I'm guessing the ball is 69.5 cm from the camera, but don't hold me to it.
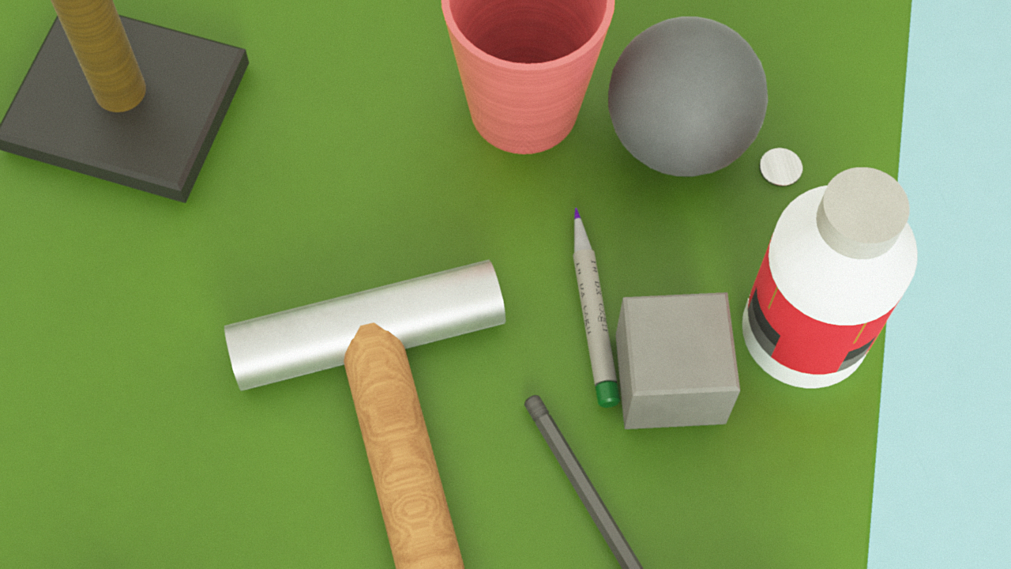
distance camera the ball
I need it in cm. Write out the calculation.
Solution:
Physical span ~ 6.5 cm
Edges: (608, 96), (767, 96)
Span in the image = 767 - 608 = 159 px
Focal length ~ 1490 px
Depth = focal length * physical span / span in the image = 1490 * 6.5 / 159 = 60.9 cm
